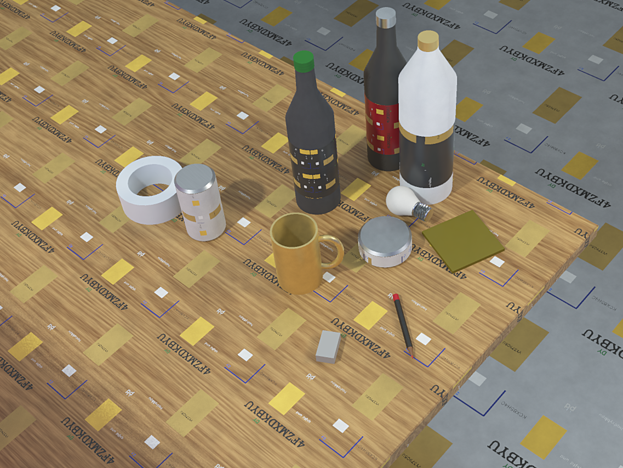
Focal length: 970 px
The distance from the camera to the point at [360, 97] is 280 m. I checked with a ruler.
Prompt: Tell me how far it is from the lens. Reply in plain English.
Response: I think there's been a mix-up: it looks like 283 centimetres, not 280 m.

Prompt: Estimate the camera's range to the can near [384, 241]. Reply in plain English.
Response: Around 152 centimetres.

